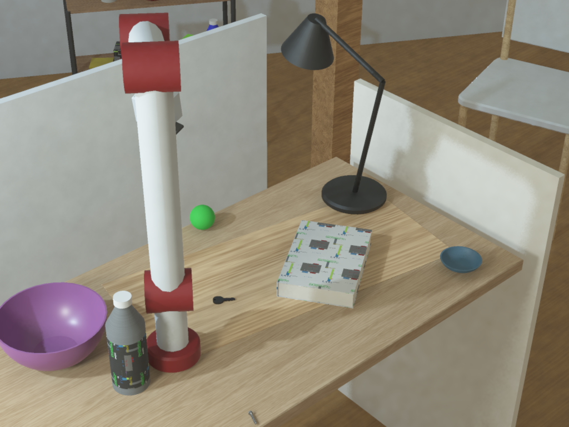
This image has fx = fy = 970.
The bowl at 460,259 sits 2 metres from the camera.
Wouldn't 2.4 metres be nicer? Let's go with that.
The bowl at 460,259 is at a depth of 2 metres.
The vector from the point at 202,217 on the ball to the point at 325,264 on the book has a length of 0.3 metres.
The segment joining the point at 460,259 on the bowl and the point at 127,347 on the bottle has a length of 0.74 metres.
